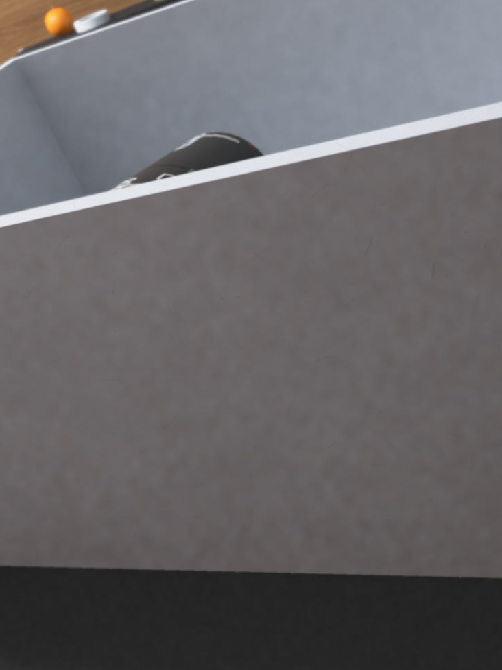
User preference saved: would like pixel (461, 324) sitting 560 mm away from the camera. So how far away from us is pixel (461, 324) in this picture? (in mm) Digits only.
167
